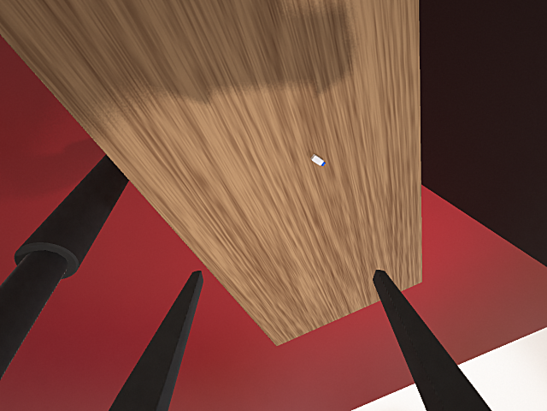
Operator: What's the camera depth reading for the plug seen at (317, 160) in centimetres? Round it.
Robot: 44
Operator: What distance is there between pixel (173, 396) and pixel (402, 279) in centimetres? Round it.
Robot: 245
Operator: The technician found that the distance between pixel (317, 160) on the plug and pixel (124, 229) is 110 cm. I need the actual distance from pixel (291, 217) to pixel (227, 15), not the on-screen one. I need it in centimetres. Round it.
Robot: 34
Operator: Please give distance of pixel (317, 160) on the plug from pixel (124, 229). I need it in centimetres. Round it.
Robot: 110
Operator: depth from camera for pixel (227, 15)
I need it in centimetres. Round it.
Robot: 31
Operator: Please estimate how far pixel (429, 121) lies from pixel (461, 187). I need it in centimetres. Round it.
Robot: 26
